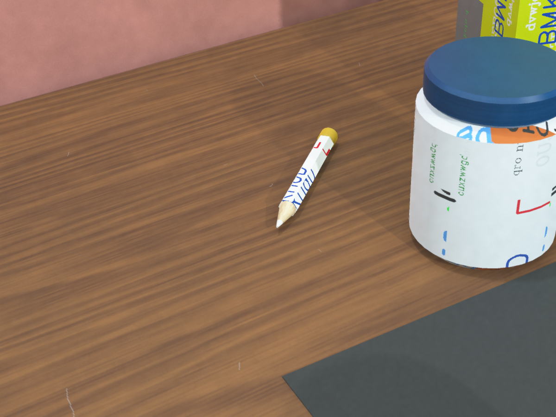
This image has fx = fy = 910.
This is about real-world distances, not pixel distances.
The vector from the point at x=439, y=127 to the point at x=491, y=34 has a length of 115 millimetres.
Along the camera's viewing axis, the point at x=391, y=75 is 622 millimetres out.
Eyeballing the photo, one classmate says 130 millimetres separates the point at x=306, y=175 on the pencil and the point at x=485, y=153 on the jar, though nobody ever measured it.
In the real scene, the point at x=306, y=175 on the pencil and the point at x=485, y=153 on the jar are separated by 127 millimetres, point to point.
